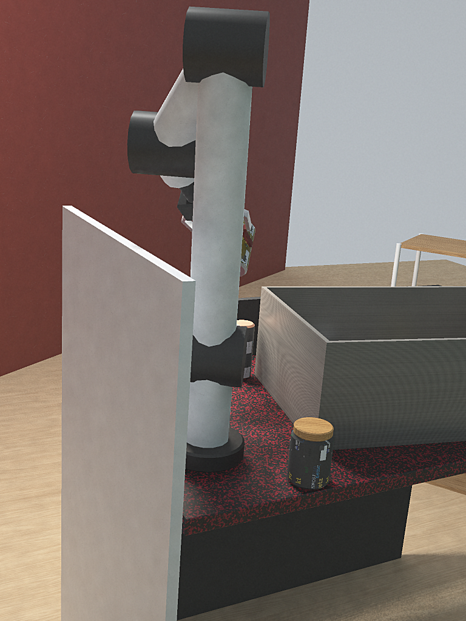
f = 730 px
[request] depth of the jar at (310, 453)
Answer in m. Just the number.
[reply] 1.23
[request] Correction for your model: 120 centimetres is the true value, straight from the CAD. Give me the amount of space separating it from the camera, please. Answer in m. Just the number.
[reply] 1.2
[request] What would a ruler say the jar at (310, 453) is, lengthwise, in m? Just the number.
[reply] 0.12
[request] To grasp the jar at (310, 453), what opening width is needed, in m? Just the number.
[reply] 0.07
